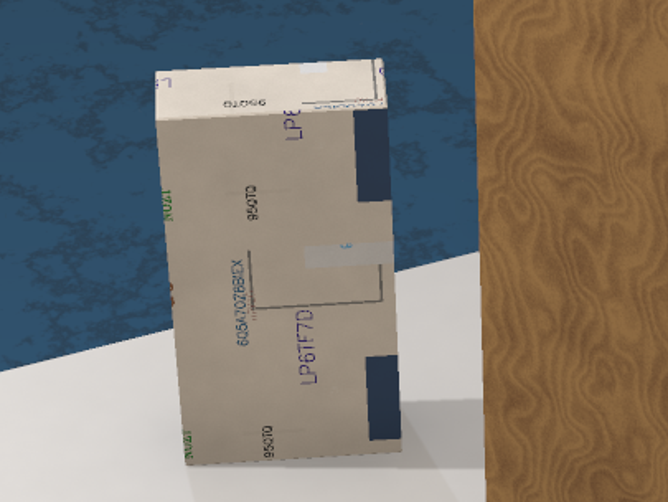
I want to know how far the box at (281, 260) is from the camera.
Approx. 1.51 m.
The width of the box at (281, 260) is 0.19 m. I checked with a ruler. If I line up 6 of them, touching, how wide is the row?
1.14 m.
